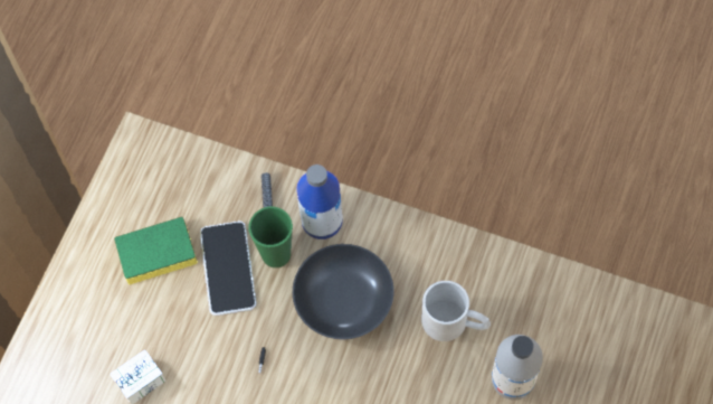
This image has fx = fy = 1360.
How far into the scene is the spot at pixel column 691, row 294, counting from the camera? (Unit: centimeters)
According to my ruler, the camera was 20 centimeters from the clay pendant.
About 271 centimeters
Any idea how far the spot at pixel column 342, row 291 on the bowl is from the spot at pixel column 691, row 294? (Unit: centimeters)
About 94 centimeters
